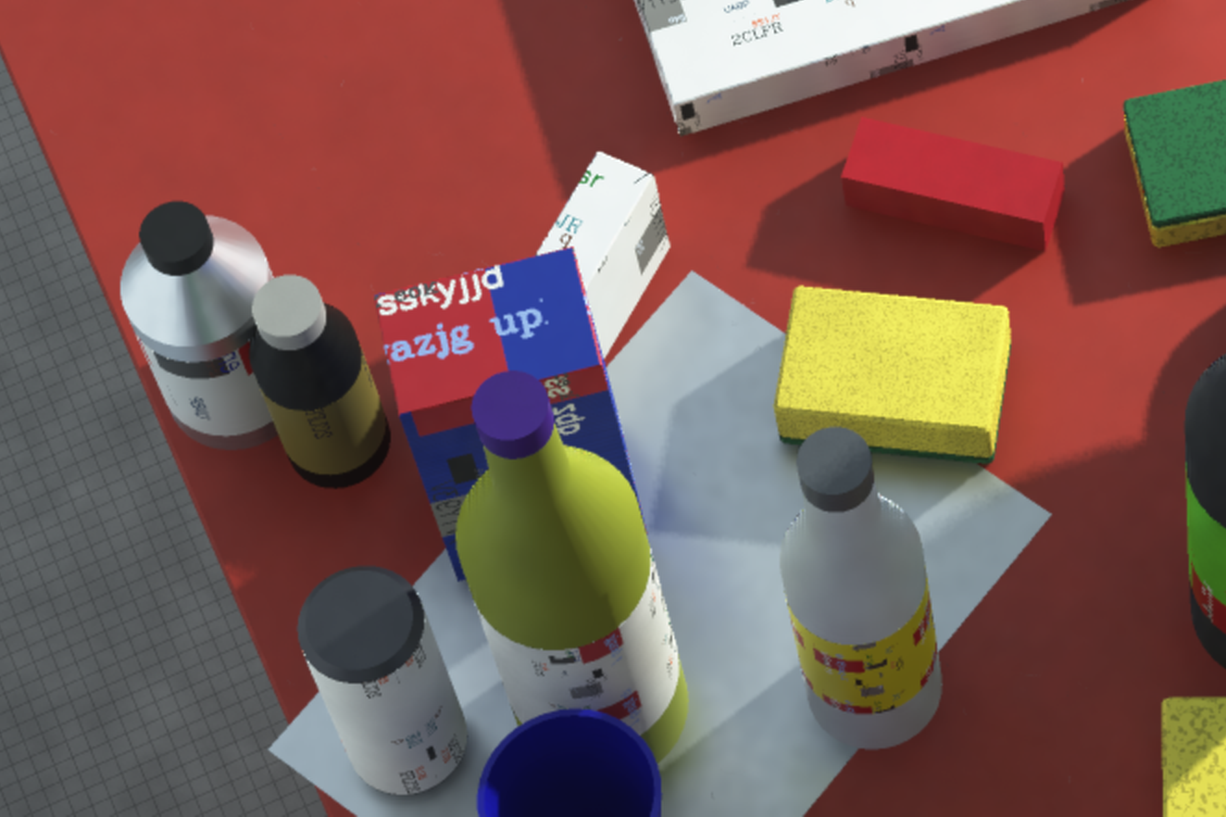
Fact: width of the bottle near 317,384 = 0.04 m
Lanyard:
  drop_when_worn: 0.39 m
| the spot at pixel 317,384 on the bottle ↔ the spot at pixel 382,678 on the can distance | 0.14 m. |
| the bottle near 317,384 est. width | 0.04 m. |
